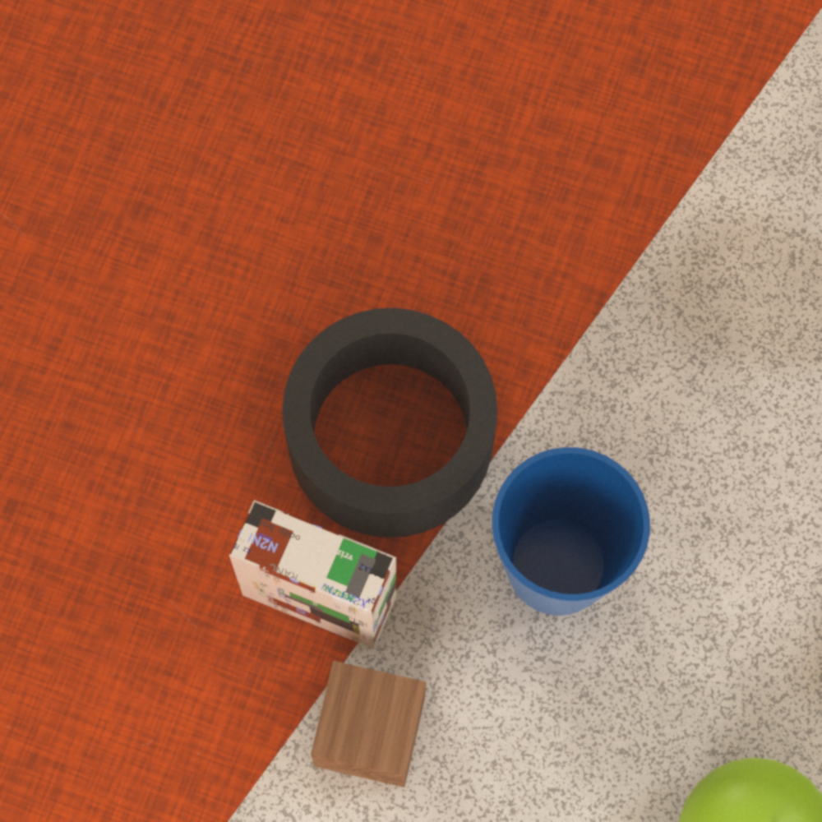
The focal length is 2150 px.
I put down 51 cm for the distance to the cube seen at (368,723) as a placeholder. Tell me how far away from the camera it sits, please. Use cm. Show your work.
Physical size ~ 4.5 cm
Opposite edges: (321, 712), (416, 734)
Apparent size = sqrt((416 - 321)**2 + (734 - 712)**2) = 98 px
Distance = focal length * physical size / apparent size = 2150 * 4.5 / 98 = 98.7 cm
